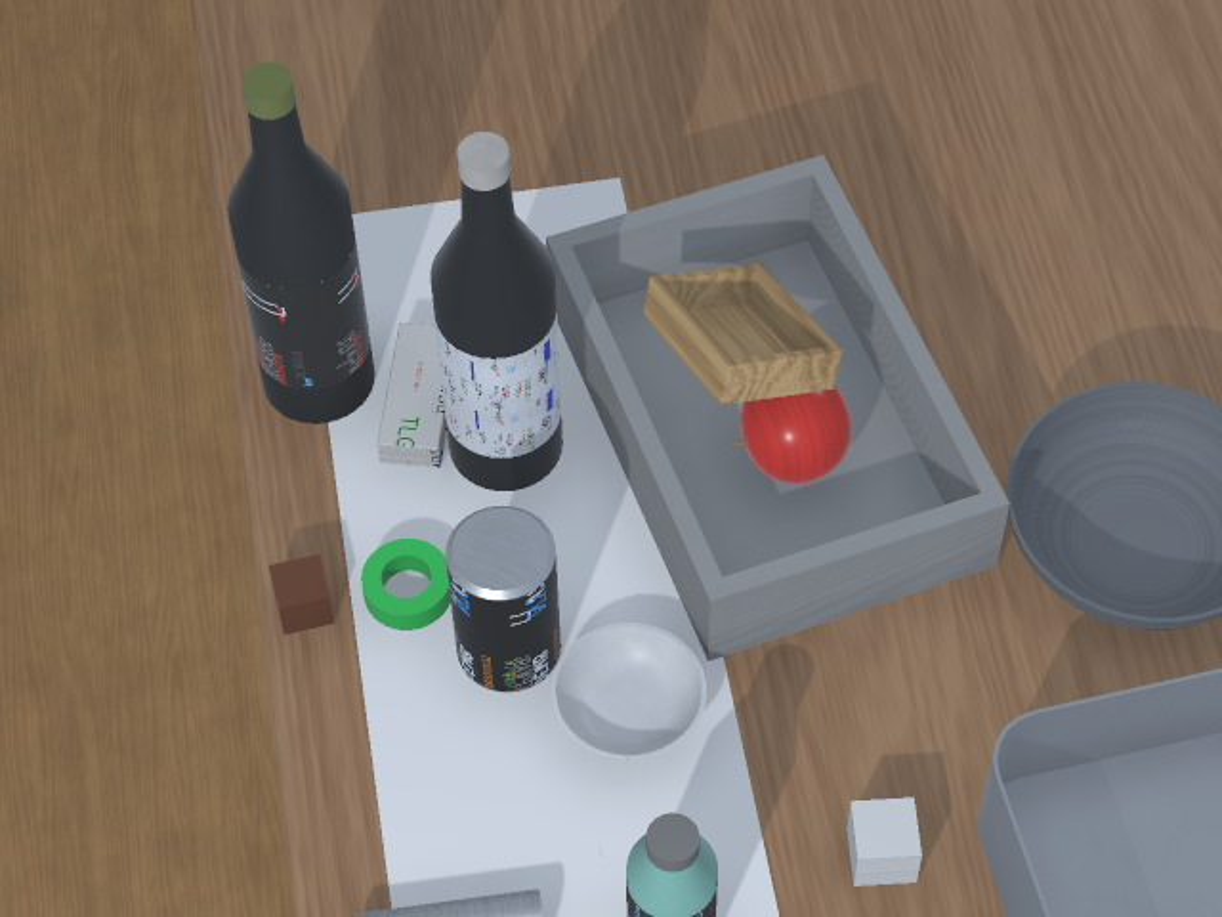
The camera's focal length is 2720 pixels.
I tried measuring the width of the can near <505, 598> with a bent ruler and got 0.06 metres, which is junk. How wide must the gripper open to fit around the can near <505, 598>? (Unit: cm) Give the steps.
Distance ≈ 163.4 cm
Endpoints: (451, 603), (556, 594)
Size in the image = √((556 − 451)² + (603 − 594)²) = 105 px
True size = distance × size in the image ÷ focal length = 163.4 × 105 ÷ 2720 = 6.3 cm
